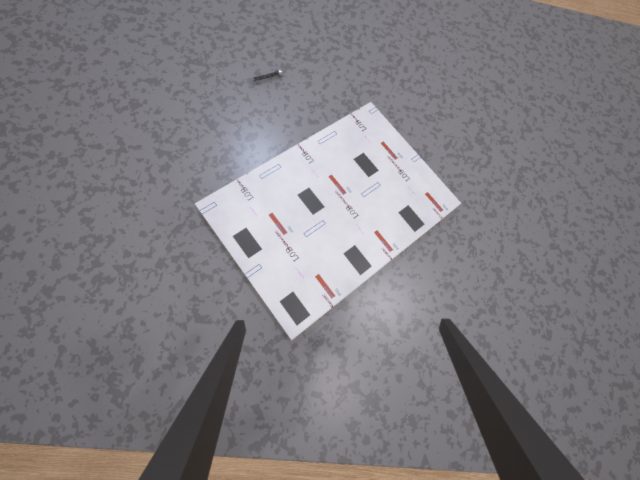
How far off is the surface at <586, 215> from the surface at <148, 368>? 517 millimetres.
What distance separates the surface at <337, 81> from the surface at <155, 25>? 235 millimetres.
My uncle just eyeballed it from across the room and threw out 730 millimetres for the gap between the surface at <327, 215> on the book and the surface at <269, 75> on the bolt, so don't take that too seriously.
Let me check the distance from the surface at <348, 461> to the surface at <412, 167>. 301 millimetres.
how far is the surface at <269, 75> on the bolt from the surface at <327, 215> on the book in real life 193 millimetres.
